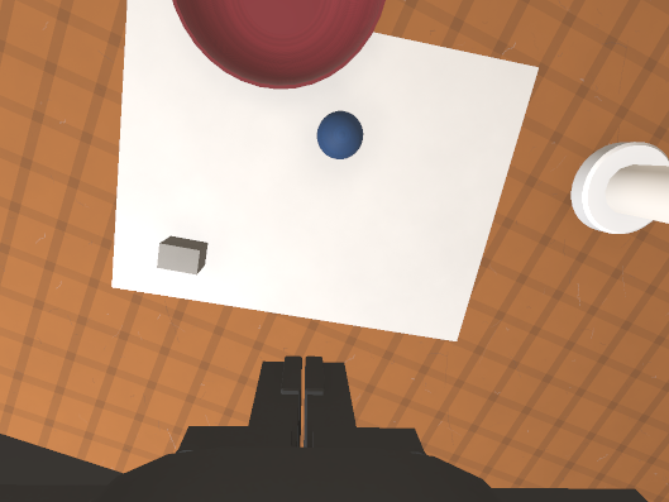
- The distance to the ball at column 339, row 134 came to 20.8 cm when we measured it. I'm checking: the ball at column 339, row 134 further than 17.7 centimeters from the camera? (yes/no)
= yes
